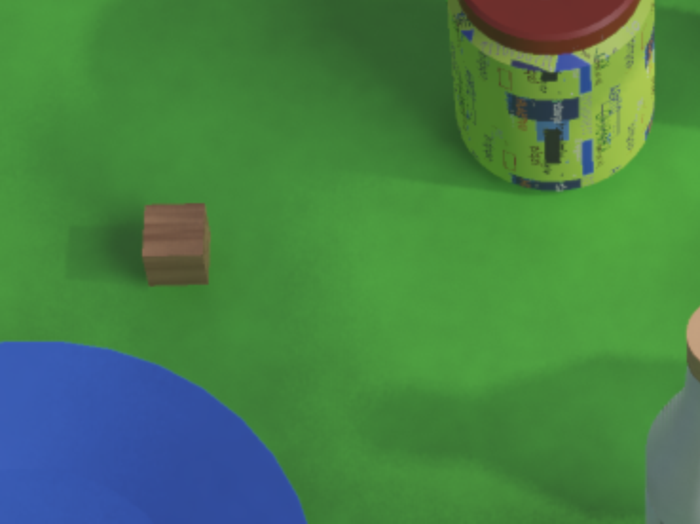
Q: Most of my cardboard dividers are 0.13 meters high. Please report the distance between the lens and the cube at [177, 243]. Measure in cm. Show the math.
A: Actual size ≈ 2.9 cm
Opposite edges: (143, 244), (209, 244)
Size in pixels = 209 - 143 = 66 px
Focal length ≈ 3800 px
Distance from the camera = focal length · actual size / size in pixels = 3800 · 2.9 / 66 = 167.0 cm
